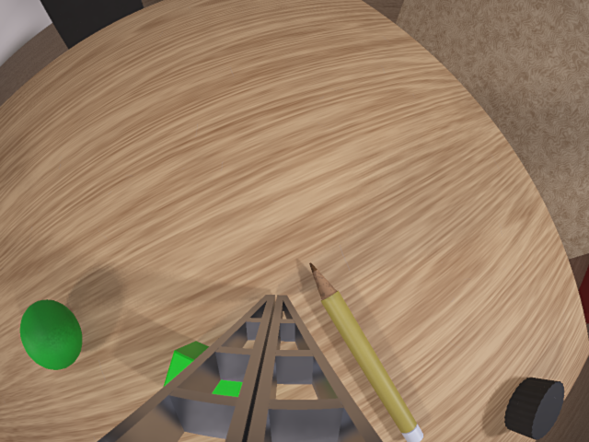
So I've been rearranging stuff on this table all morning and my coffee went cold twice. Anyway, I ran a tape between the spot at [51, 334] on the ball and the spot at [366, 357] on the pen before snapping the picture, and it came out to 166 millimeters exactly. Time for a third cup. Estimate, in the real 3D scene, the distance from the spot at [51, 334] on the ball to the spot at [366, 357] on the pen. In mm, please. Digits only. 166
